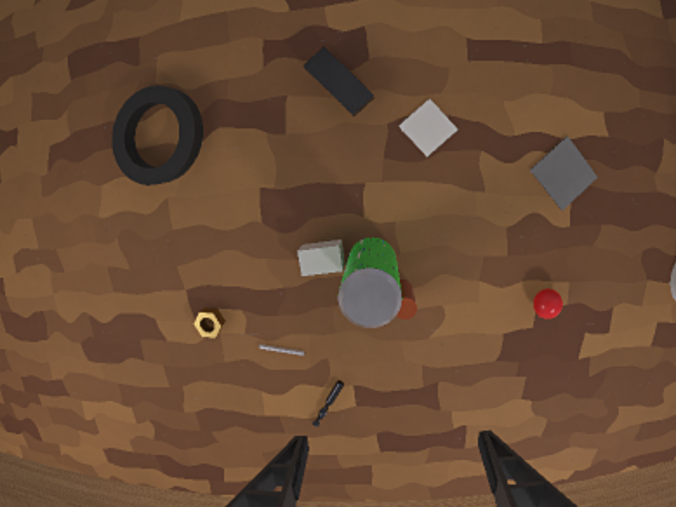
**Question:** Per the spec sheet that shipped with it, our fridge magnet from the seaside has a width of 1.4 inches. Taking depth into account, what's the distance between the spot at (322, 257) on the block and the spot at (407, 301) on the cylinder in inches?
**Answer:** 4 inches

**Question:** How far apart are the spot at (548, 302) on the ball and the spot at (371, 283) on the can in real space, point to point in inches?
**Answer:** 9.1 inches

